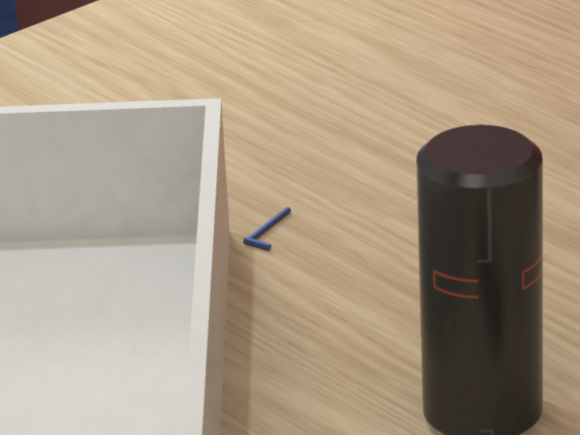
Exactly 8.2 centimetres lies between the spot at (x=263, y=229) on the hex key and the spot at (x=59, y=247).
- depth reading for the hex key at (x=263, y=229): 110.4 centimetres
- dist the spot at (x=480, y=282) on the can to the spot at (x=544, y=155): 23 centimetres
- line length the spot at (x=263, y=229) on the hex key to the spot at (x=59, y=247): 8.2 centimetres
